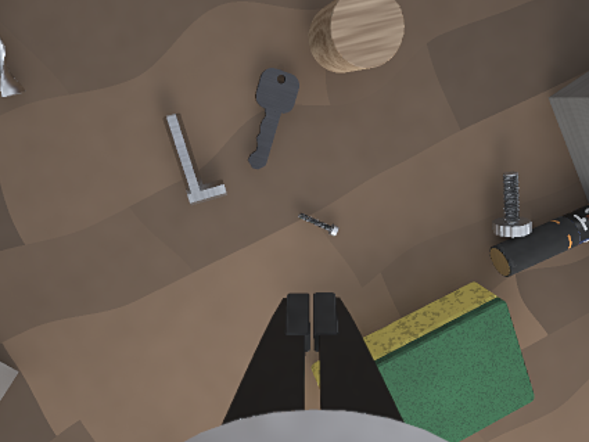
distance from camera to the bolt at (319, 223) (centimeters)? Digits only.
23.7
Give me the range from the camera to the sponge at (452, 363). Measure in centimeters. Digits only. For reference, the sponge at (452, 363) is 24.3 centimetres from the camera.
24.3
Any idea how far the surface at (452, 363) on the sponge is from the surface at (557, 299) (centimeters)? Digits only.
9.1
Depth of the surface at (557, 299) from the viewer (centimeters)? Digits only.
28.3
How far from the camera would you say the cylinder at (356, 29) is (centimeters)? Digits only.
18.4
